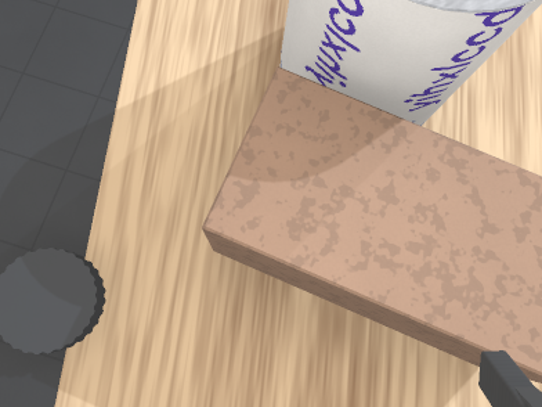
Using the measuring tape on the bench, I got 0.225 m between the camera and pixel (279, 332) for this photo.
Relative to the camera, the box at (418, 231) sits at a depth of 0.164 m.
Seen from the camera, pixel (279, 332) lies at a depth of 0.225 m.
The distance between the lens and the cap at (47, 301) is 0.209 m.
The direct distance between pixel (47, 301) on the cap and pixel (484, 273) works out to 0.171 m.
